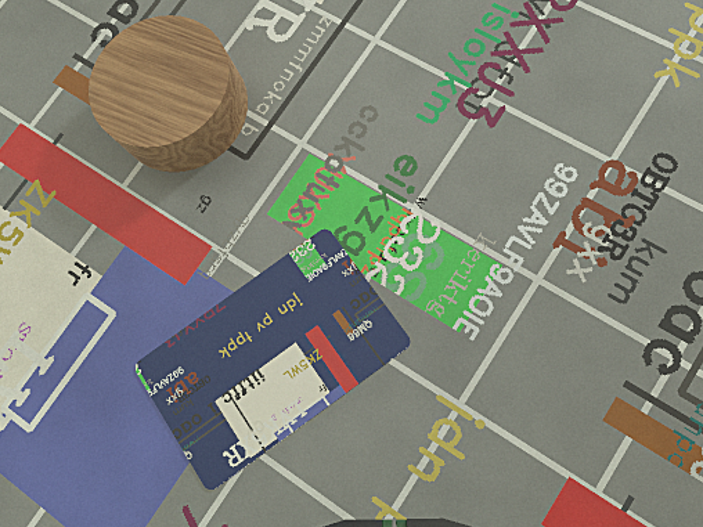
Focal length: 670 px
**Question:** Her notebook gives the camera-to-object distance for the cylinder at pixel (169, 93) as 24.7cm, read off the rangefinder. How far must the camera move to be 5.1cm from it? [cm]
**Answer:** That would be 19.6cm.

